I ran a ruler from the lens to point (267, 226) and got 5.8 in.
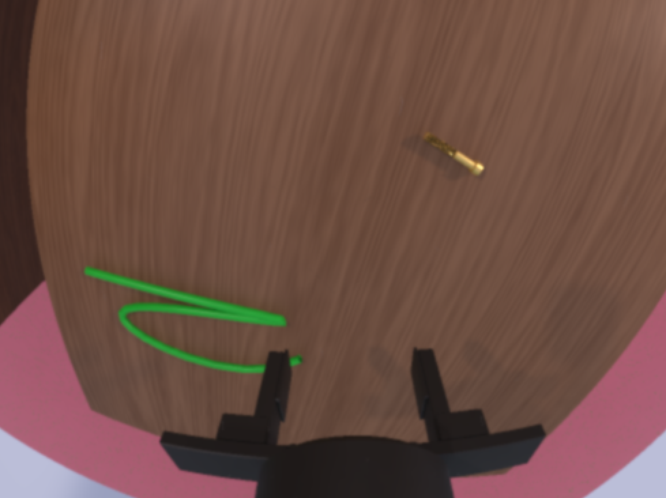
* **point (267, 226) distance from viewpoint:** 5.8 in
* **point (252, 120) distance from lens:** 4.9 in
